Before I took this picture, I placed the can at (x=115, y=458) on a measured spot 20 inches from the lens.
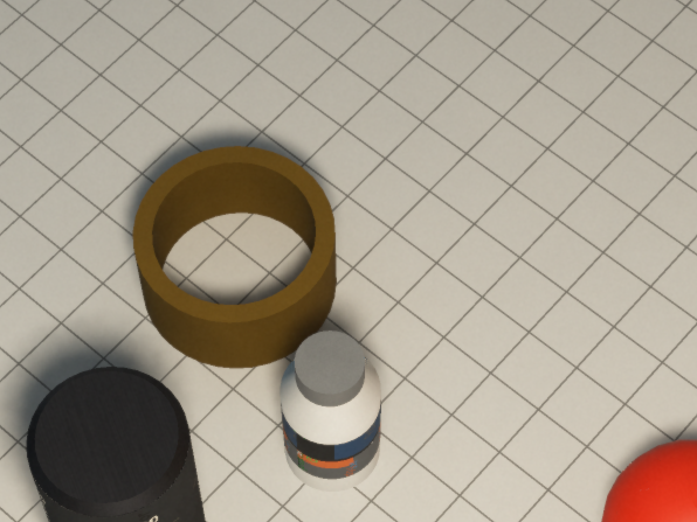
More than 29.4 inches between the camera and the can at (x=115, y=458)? No
